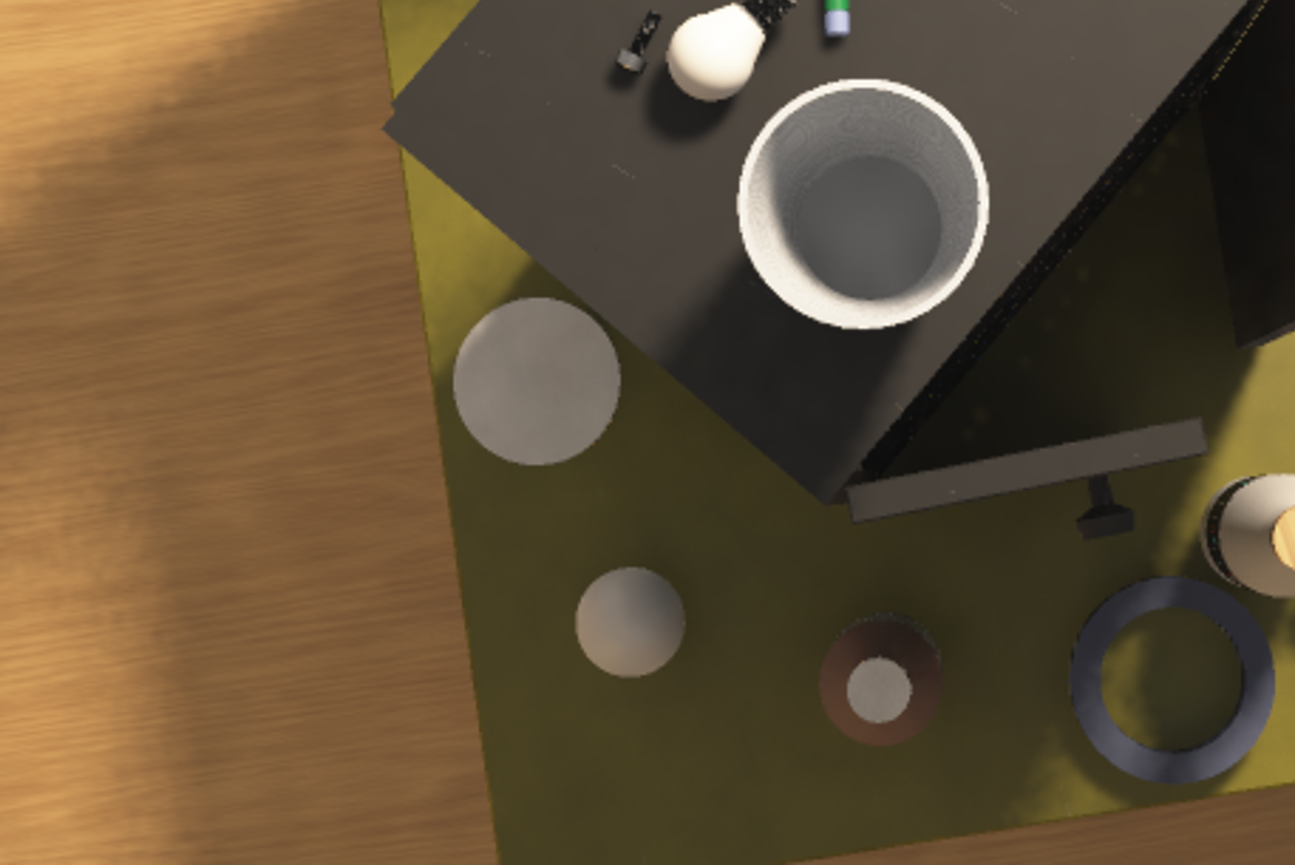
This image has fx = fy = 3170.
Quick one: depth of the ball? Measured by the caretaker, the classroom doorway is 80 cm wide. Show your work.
Real size ≈ 5.5 cm
Edge pixels: (582, 646), (679, 598)
Apparent size = √((679 − 582)² + (646 − 598)²) = 108 px
Distance = focal length × real size ÷ apparent size = 3170 × 5.5 ÷ 108 = 161.4 cm
